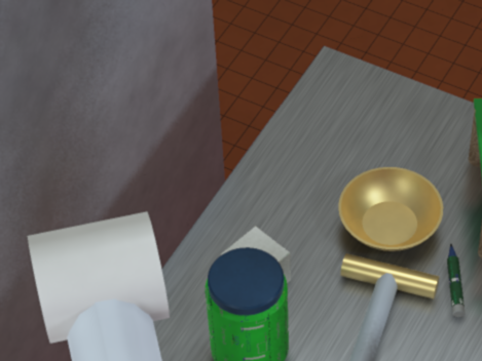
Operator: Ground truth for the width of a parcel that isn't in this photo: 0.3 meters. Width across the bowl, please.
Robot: About 0.12 meters.
